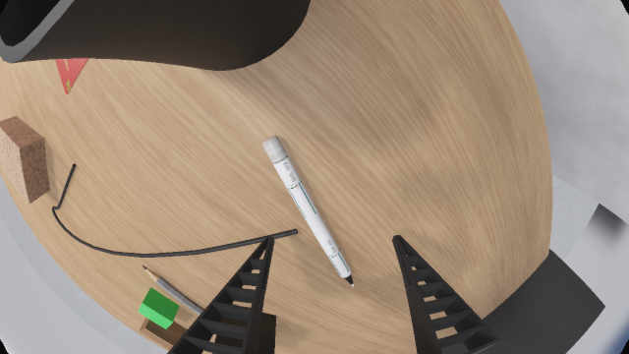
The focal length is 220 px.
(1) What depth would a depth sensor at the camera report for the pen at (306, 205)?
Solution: around 125 millimetres
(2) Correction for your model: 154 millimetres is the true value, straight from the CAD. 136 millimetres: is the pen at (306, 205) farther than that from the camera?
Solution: yes
